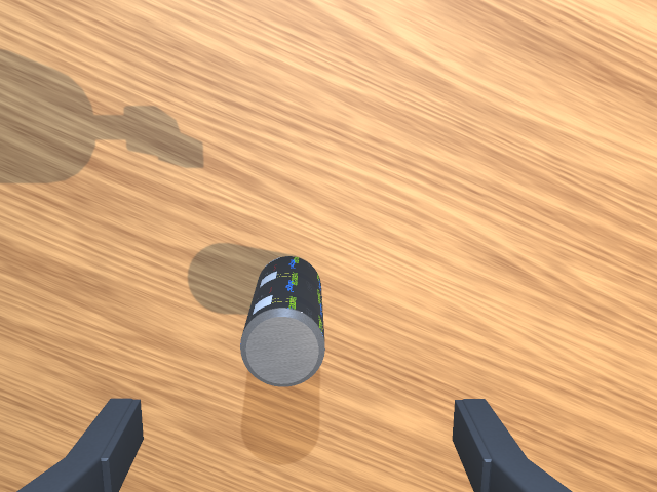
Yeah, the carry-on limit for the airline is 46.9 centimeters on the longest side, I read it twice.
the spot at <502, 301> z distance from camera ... 51.1 centimeters
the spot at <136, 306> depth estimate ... 50.3 centimeters
